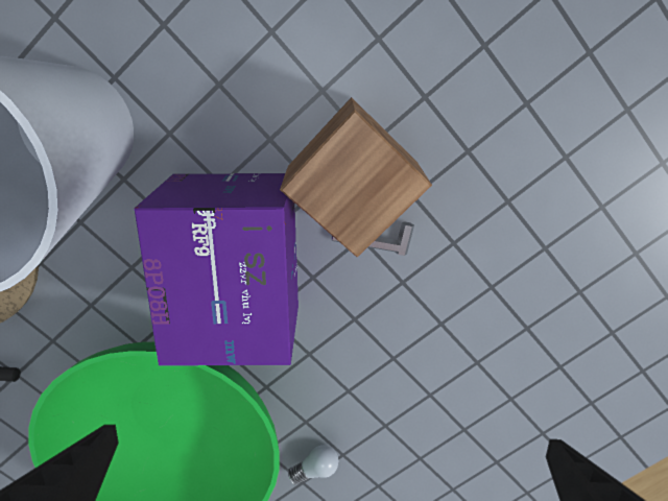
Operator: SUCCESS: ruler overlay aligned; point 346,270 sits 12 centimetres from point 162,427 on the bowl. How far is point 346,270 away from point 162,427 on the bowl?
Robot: 12 centimetres.
